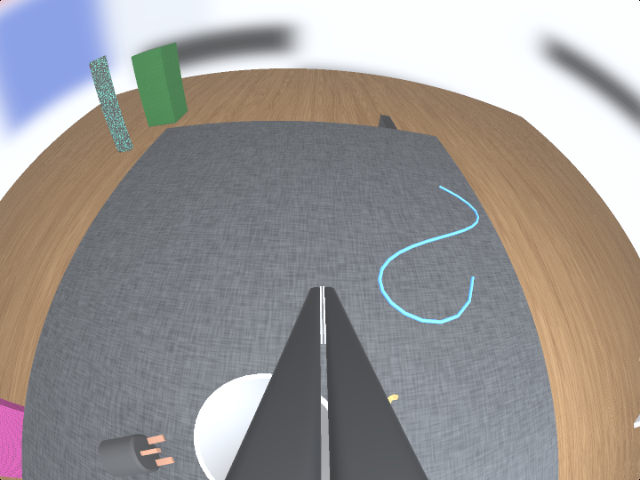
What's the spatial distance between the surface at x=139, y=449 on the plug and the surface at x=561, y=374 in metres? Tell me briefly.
Roughly 1.591 meters in a straight line.

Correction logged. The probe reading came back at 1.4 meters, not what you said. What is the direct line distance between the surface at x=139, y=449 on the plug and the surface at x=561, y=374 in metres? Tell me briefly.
From what you told me, 1.4 meters.

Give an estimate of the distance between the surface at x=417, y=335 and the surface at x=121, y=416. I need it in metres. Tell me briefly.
Straight line: 0.285 meters.

